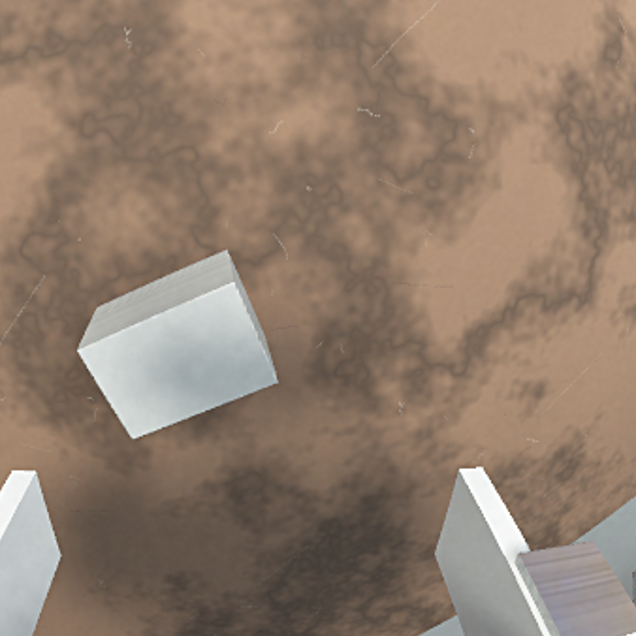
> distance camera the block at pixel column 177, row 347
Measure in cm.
15.5
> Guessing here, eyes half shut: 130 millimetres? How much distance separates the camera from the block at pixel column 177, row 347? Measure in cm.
15.5
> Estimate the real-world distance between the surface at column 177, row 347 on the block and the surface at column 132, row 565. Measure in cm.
15.7
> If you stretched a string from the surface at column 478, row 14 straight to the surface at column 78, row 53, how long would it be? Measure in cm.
14.7
